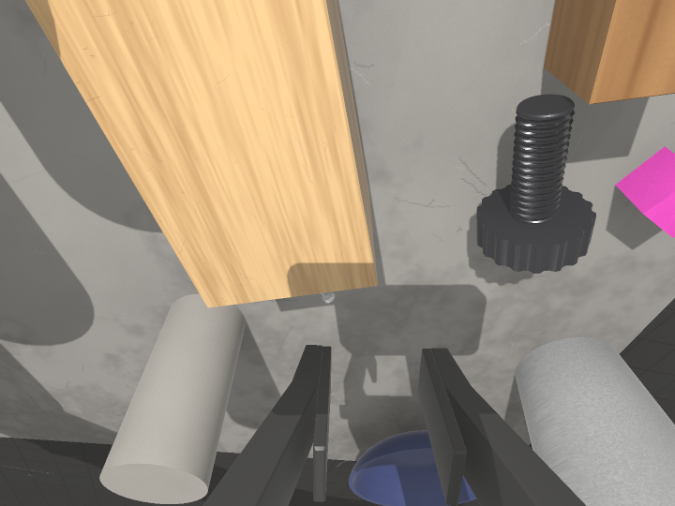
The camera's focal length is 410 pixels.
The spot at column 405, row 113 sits 14.2 cm from the camera.
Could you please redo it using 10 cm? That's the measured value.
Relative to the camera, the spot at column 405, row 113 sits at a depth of 10 cm.
